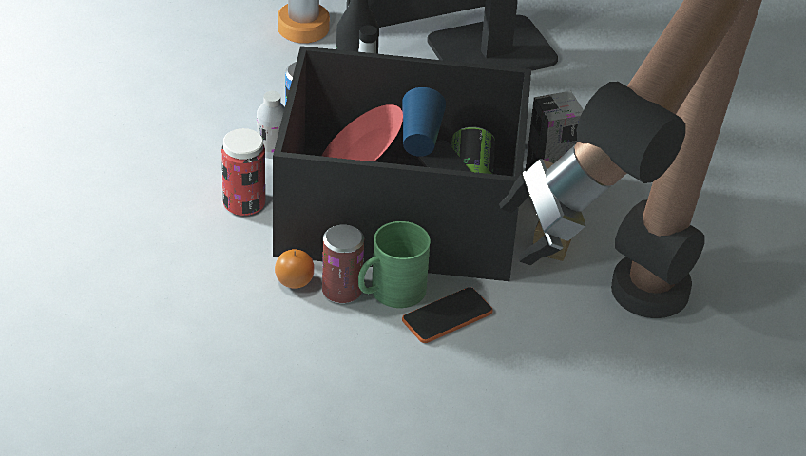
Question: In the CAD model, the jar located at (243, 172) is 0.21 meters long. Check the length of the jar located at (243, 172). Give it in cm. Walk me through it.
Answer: Real size = 21.0 cm (given)
Answer: 21.0 cm
